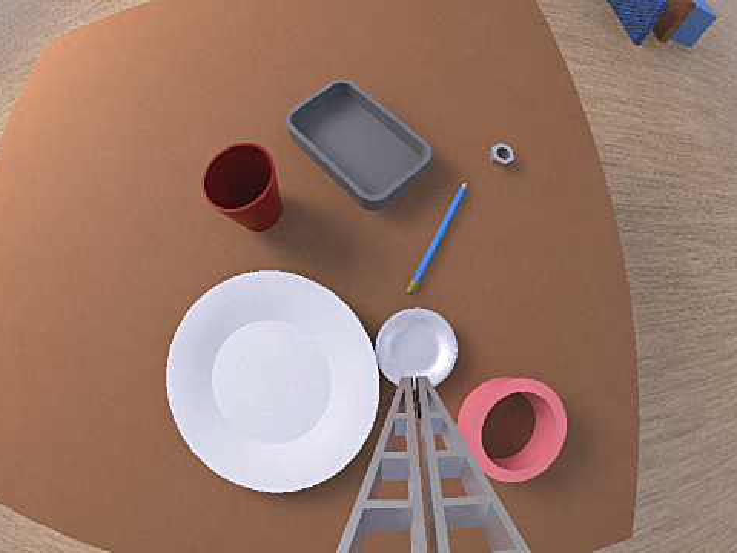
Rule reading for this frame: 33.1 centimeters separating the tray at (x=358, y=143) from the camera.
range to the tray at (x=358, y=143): 33.1 centimeters
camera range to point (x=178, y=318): 29.8 centimeters
